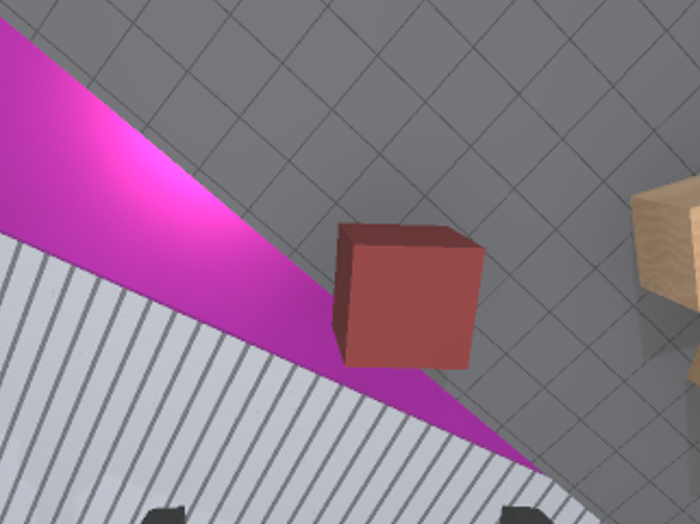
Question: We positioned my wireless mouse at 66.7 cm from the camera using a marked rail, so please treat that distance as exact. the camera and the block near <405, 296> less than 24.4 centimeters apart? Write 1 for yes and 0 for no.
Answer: 1

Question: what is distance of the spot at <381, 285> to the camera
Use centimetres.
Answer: roughly 17.6 centimeters

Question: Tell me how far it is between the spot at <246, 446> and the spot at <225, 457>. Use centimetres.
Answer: roughly 5.4 centimeters

